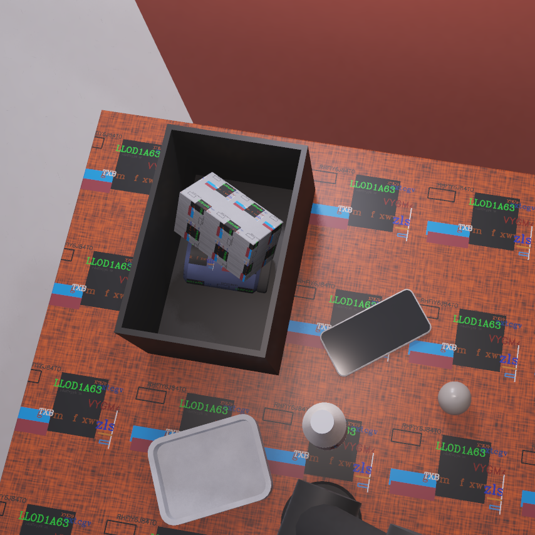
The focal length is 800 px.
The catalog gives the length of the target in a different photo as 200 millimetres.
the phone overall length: 158 millimetres.
